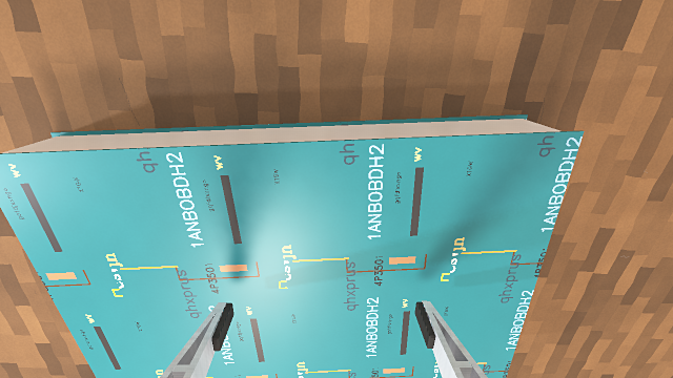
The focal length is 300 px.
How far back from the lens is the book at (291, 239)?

112 mm

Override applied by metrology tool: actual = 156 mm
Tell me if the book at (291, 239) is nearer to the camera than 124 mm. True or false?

false

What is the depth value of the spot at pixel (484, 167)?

143 mm

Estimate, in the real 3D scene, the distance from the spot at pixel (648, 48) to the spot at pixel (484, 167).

123 mm

